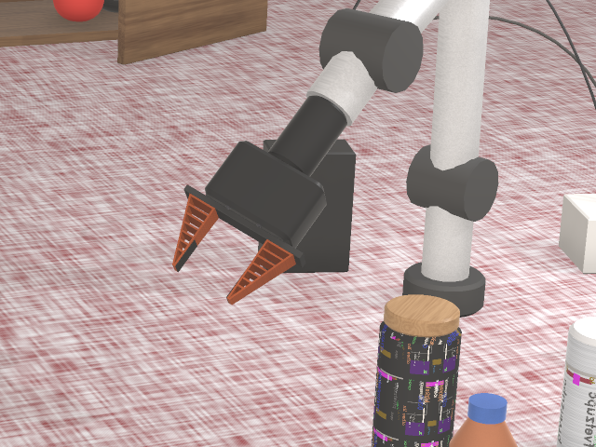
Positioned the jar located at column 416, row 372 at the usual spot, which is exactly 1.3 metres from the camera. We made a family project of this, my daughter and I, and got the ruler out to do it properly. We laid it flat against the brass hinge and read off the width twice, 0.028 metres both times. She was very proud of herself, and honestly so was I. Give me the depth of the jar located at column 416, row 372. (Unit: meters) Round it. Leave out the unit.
1.3
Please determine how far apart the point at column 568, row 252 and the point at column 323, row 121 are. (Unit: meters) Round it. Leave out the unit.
0.4
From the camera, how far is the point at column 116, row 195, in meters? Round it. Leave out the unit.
1.9
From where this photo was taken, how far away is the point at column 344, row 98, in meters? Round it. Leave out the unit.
1.4
